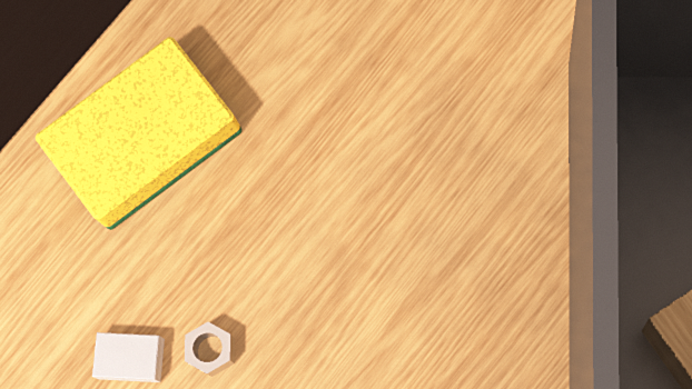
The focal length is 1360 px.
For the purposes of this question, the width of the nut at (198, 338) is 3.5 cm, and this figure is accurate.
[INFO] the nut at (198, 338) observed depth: 83.2 cm
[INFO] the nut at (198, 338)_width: 3.5 cm
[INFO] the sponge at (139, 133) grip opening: 7.3 cm
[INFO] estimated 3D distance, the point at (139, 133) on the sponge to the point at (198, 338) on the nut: 13.1 cm
